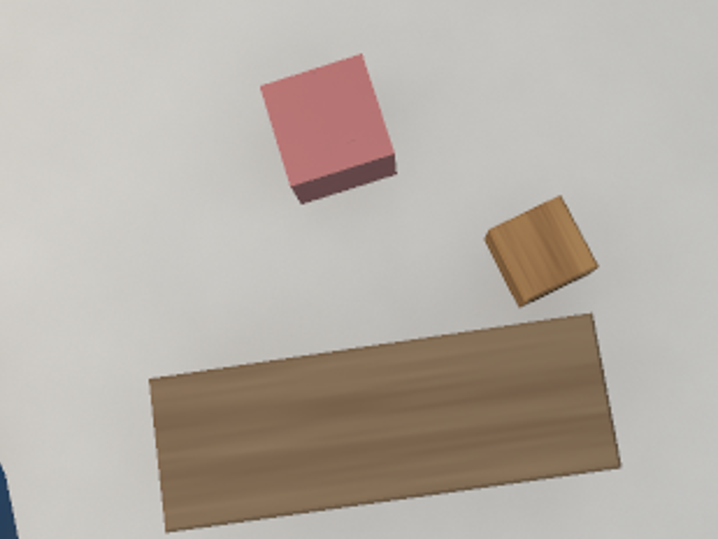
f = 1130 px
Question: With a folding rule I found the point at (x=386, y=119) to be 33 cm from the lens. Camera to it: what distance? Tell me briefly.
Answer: The camera is 33 cm from the point at (x=386, y=119).

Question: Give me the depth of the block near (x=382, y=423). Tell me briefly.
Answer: 27.9 cm from the camera.

